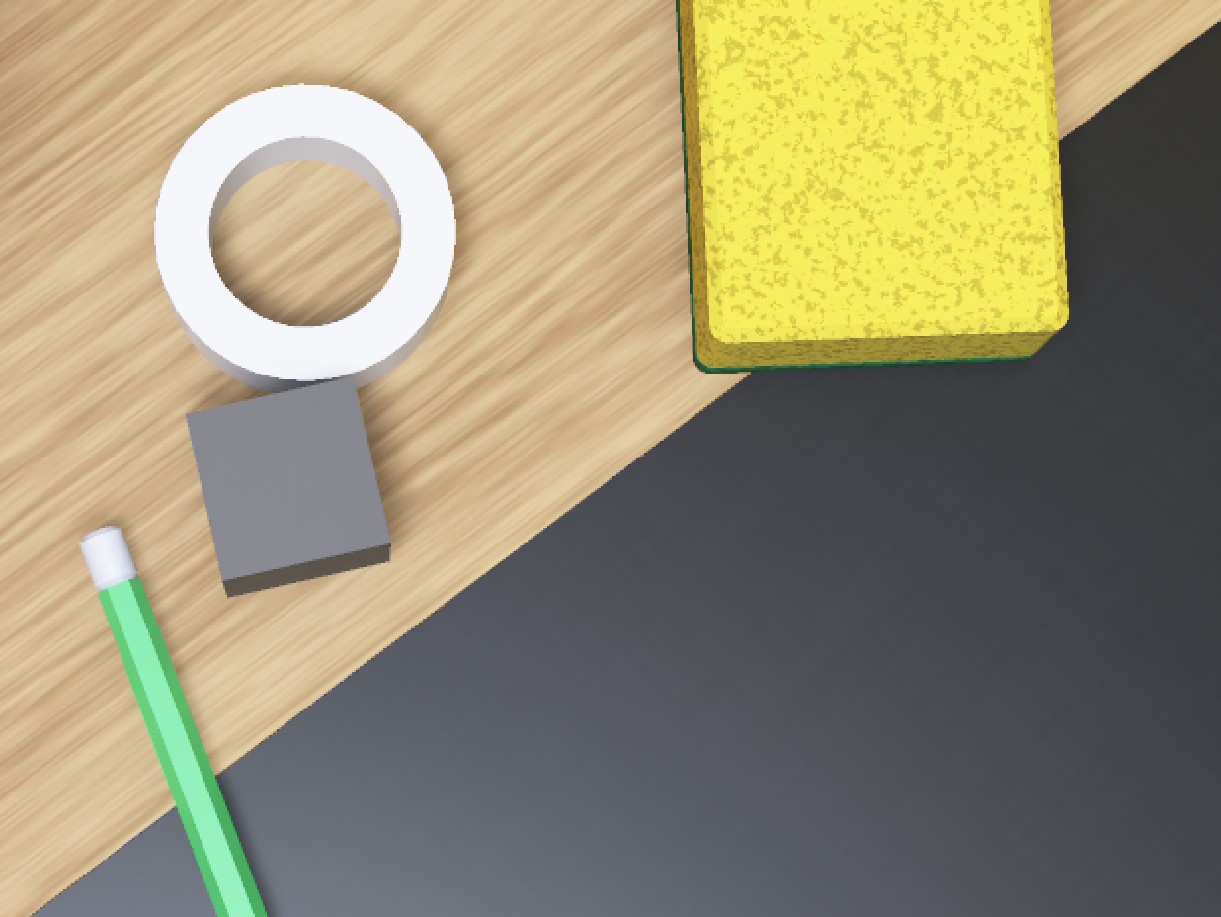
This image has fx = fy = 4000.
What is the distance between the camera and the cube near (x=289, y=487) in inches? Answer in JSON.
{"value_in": 25}
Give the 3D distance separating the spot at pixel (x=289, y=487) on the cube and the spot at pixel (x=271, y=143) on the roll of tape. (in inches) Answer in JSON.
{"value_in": 2}
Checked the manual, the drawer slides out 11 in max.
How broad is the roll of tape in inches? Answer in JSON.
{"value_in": 2}
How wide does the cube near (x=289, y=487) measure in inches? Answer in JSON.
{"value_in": 1}
